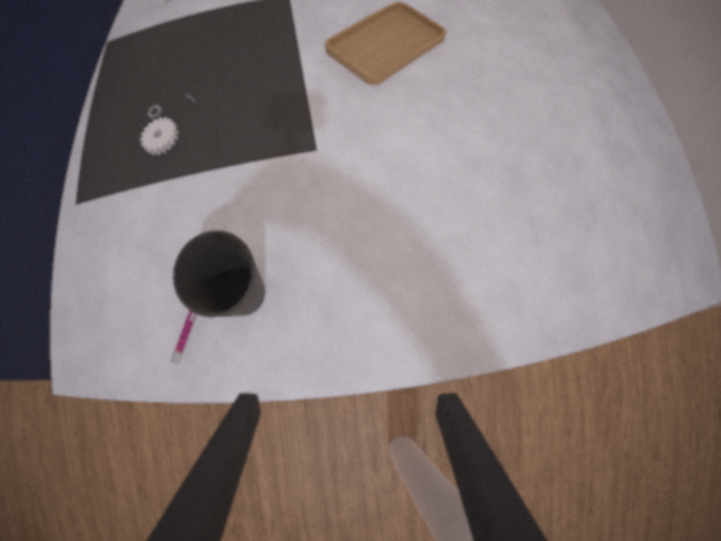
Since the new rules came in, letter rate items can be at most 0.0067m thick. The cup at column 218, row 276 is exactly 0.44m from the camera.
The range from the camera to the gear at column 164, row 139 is 0.49m.
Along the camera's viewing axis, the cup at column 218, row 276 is 0.44m out.
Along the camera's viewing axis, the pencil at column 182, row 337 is 0.43m out.
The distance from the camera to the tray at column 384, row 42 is 0.57m.
